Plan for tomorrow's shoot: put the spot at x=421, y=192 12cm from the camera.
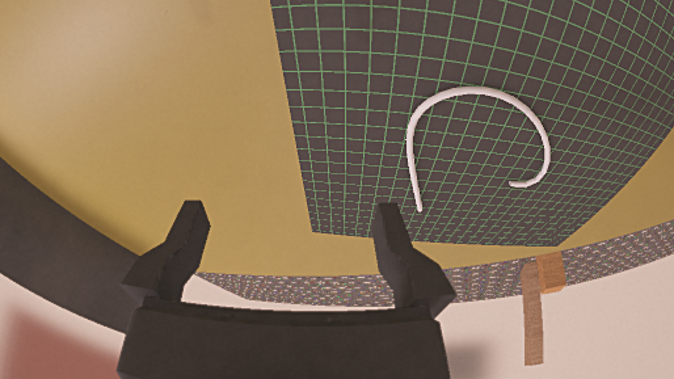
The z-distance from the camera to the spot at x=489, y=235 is 31cm.
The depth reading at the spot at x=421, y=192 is 26cm.
